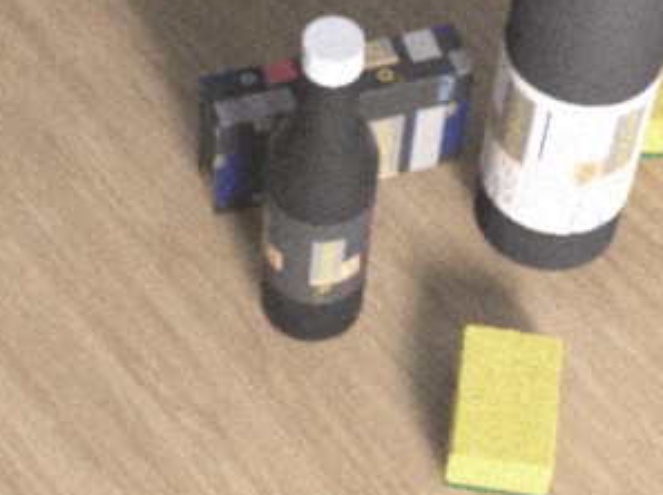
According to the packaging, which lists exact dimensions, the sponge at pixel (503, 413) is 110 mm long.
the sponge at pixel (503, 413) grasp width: 69 mm
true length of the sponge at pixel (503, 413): 110 mm
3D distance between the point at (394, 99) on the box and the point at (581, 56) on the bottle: 195 mm
